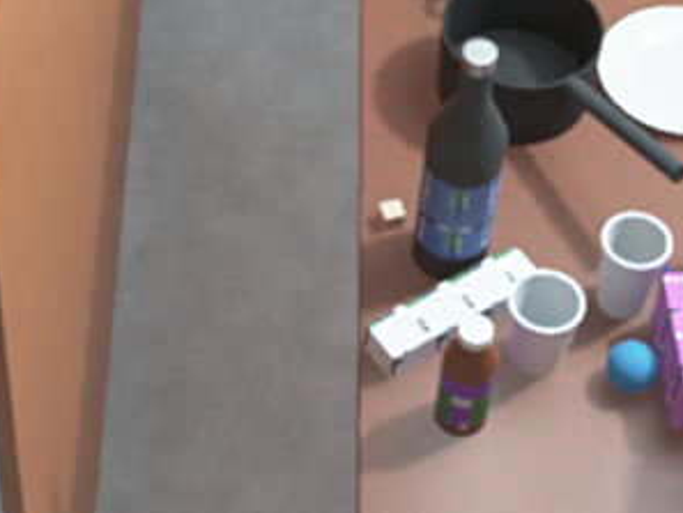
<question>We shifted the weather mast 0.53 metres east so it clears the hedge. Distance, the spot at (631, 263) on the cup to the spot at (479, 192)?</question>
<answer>0.2 metres</answer>
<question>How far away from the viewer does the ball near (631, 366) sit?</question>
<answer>2.11 metres</answer>
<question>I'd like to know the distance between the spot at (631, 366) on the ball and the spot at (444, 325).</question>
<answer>0.18 metres</answer>
